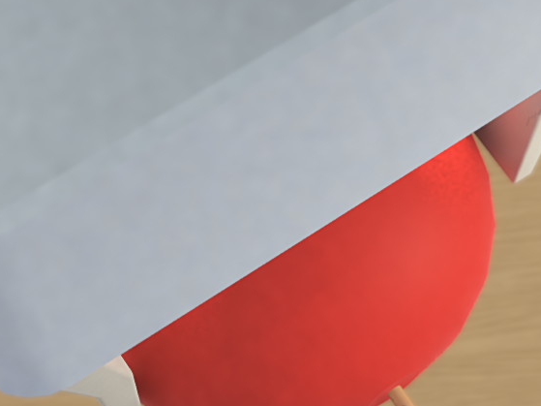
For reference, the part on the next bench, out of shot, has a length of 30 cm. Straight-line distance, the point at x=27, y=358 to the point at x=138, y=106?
Around 3.2 cm
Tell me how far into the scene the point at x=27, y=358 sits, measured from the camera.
Around 13.7 cm
